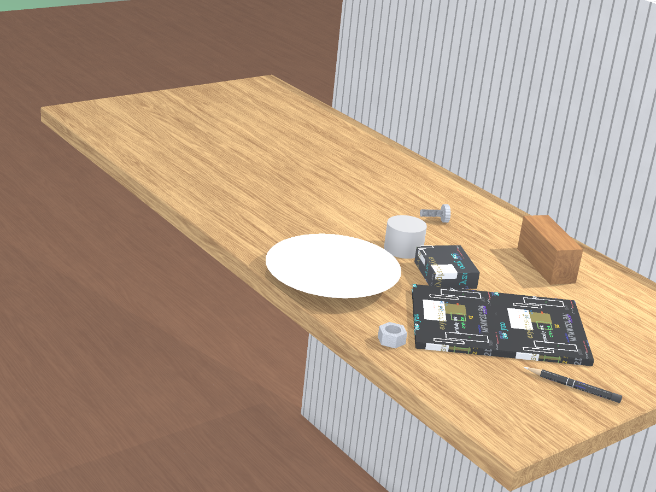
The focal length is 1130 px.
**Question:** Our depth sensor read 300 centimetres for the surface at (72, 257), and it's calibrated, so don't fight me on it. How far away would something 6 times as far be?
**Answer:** 1800 centimetres

